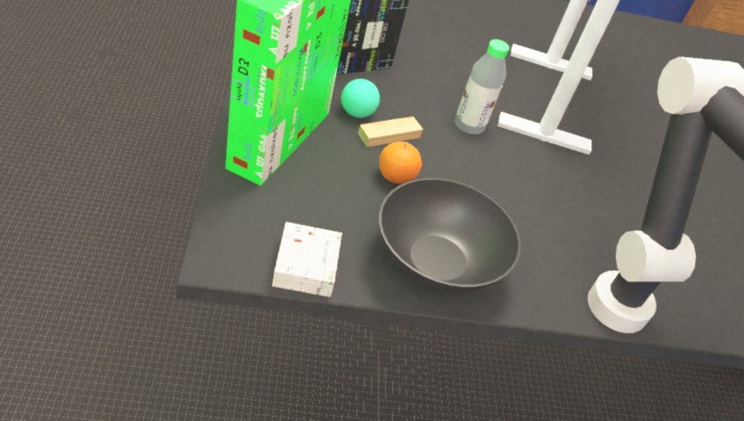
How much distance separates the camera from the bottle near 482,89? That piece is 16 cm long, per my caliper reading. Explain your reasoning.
Actual size: about 16.0 cm (your figure)
Edge pixels: (467, 131), (501, 41)
Size in the image = sqrt((501 - 467)^2 + (131 - 41)^2) = 96 px
Focal length: about 700 px
Depth = focal length * actual size / size in the image = 700 * 16.0 / 96 = 116.7 cm
